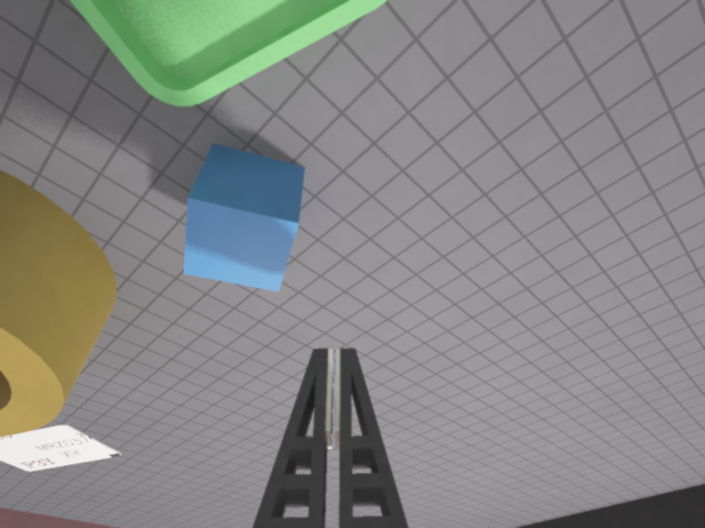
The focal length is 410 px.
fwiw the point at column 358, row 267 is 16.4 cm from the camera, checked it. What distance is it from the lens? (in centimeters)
16.4 cm
